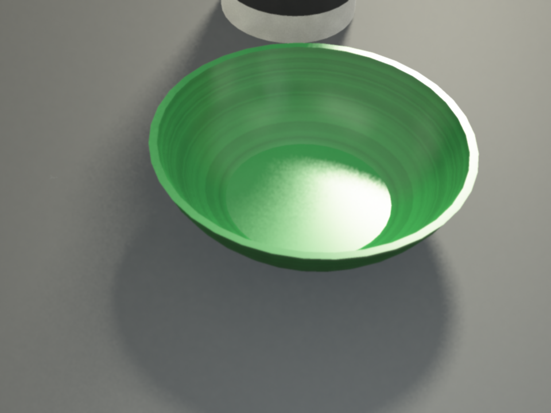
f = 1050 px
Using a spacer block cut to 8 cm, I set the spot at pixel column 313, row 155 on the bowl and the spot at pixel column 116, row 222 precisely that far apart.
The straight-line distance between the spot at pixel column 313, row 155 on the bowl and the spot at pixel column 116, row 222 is 8 cm.
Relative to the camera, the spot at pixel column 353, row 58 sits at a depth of 40 cm.
